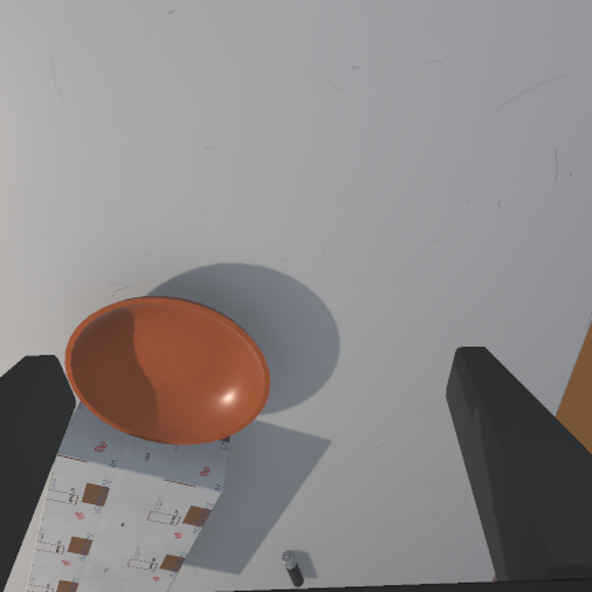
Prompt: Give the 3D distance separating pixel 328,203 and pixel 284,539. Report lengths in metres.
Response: 0.301 m.

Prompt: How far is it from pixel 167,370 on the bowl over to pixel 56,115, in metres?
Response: 0.146 m.

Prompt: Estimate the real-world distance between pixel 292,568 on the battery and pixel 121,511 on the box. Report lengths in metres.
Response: 0.178 m.

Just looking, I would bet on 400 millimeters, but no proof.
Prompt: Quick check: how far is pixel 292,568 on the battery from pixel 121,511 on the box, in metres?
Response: 0.178 m.

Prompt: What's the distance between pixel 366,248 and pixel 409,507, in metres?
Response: 0.236 m.

